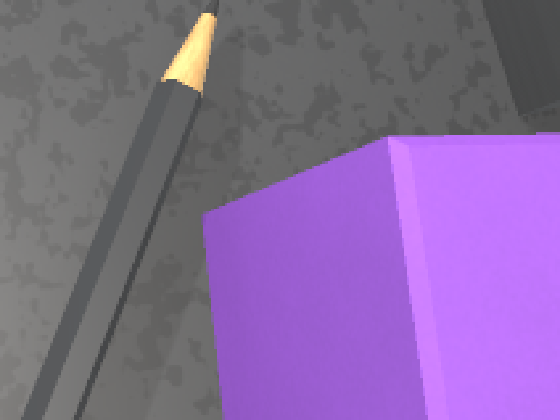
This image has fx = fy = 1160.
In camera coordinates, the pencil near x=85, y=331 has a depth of 143 millimeters.
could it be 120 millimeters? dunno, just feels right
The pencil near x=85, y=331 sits 143 millimeters from the camera.
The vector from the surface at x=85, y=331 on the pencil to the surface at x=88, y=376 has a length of 5 millimeters.
